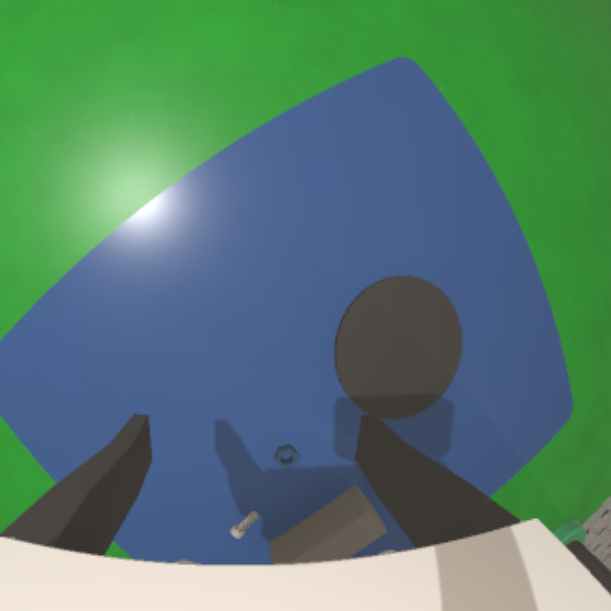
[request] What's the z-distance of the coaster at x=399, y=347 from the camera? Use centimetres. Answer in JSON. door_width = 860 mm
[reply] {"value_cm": 21.8}
